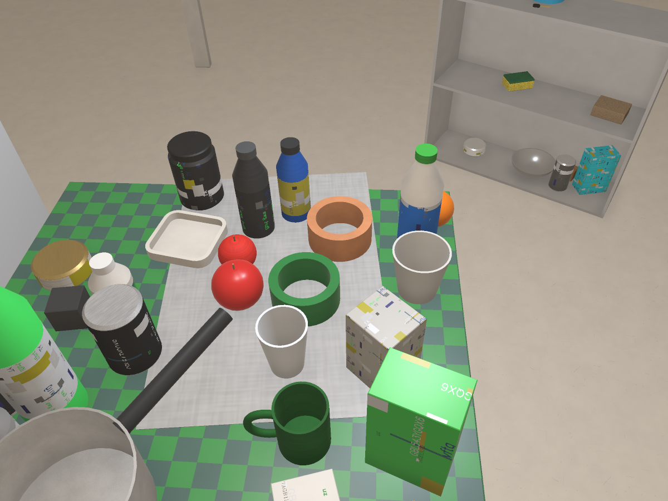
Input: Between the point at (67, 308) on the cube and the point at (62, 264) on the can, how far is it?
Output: 4 inches
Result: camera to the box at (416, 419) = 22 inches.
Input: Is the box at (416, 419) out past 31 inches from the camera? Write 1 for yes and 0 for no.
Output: 0
